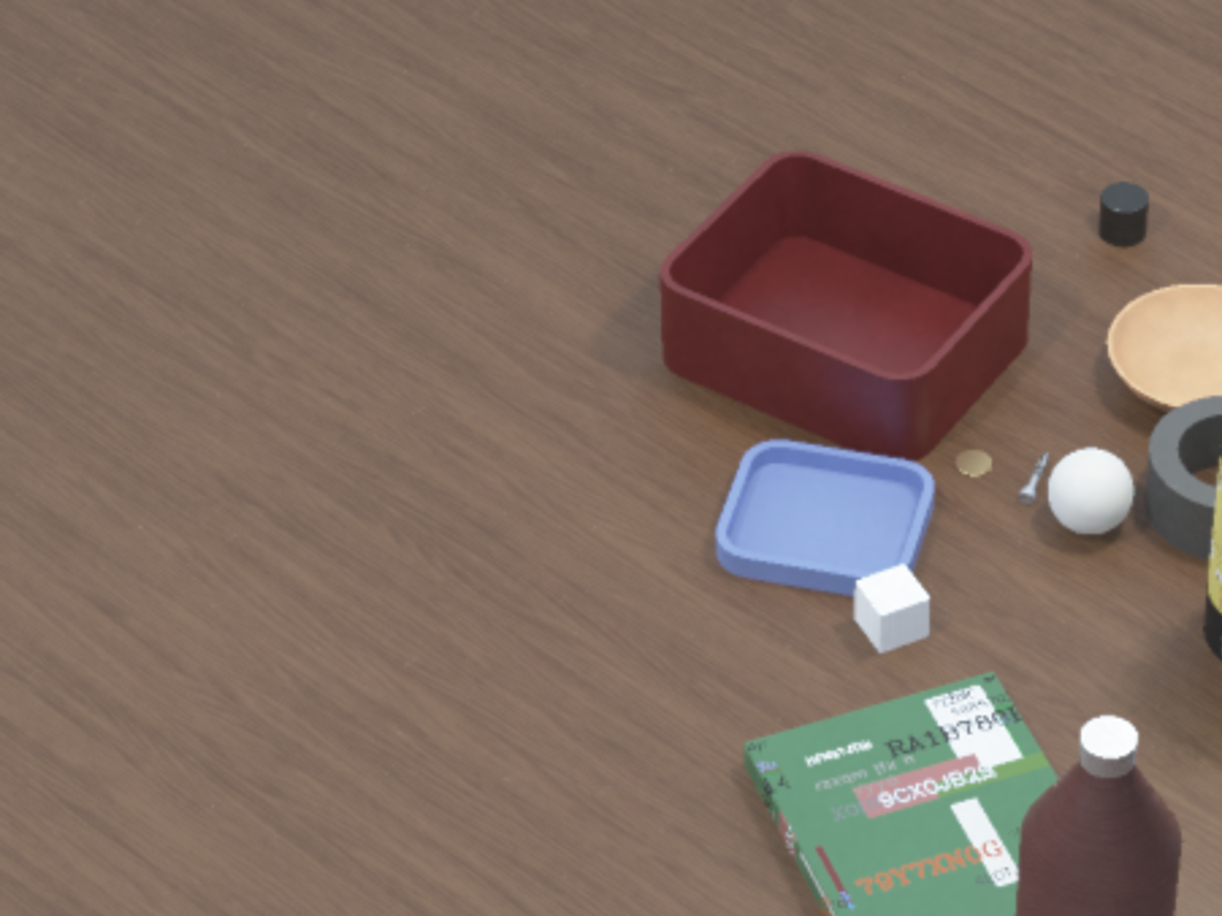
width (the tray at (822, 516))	0.13 m
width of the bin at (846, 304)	0.24 m
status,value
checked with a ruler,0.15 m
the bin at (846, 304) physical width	0.15 m
